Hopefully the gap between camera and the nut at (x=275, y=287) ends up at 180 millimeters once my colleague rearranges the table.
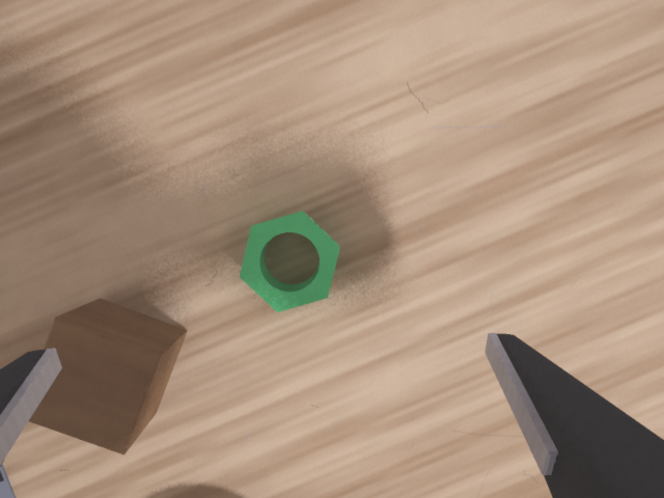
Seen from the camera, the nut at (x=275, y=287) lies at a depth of 145 millimeters.
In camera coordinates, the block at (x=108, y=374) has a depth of 130 millimeters.
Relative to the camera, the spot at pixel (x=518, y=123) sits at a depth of 156 millimeters.
